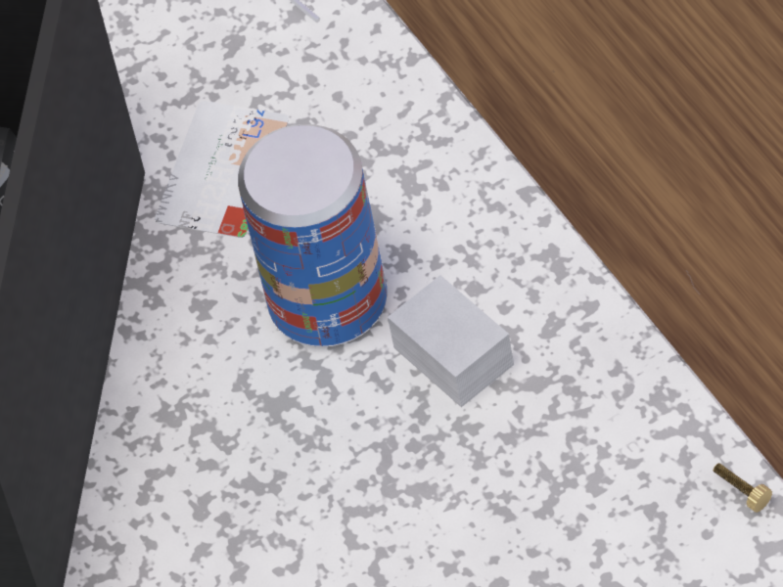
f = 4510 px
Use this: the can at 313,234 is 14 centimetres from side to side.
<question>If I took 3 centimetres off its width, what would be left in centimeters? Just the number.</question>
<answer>11</answer>
